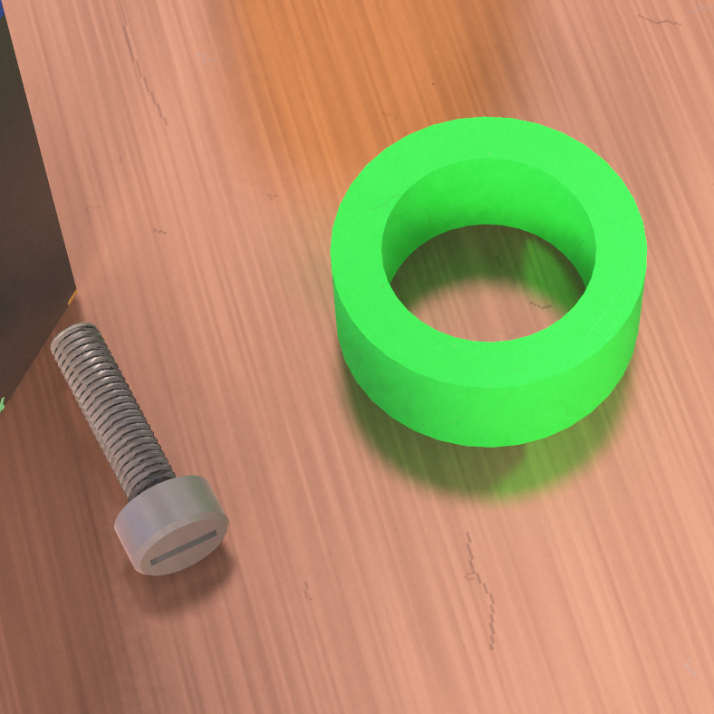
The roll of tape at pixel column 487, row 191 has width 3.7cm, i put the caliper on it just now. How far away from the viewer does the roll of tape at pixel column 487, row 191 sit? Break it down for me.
Physical span ≈ 3.7 cm, as given
Edges: (332, 282), (643, 282)
Span in pixels = 643 - 332 = 311 px
Focal length ≈ 2540 px
Distance = focal length · physical span / span in pixels = 2540 · 3.7 / 311 = 30.2 cm
